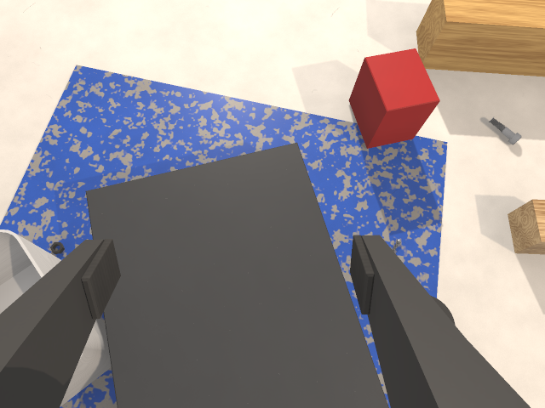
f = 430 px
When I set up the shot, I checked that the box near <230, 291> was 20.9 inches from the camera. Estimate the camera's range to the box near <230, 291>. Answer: 20.9 inches
